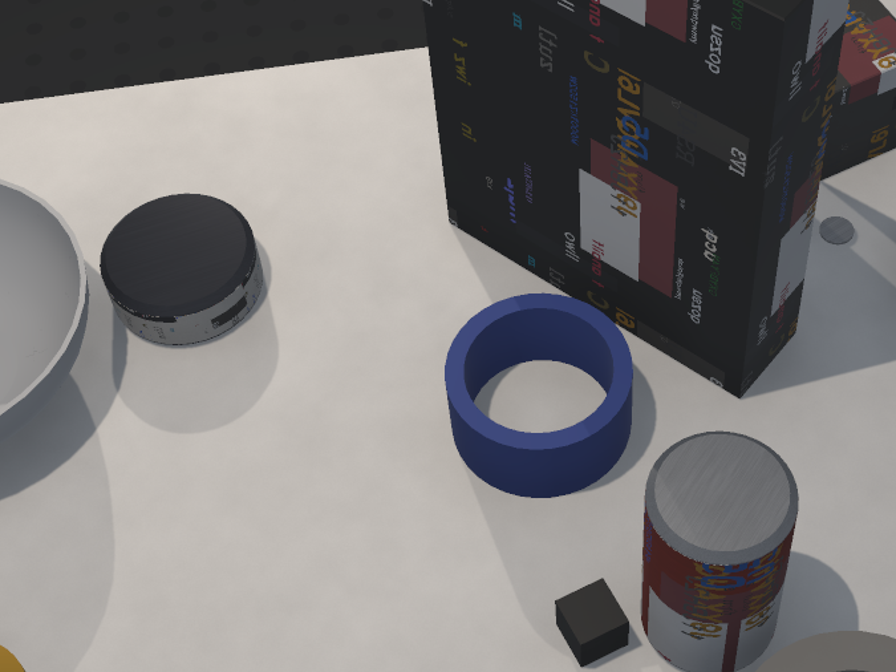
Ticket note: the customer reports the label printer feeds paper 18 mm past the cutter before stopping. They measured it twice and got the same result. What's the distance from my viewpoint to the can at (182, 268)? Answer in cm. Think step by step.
Real span ≈ 8.3 cm
Endpoints: (109, 296), (254, 242)
Apparent span = √((254 - 109)² + (296 - 242)²) = 155 px
Focal length ≈ 1710 px
Distance from the camera = focal length · real span / apparent span = 1710 · 8.3 / 155 = 91.6 cm
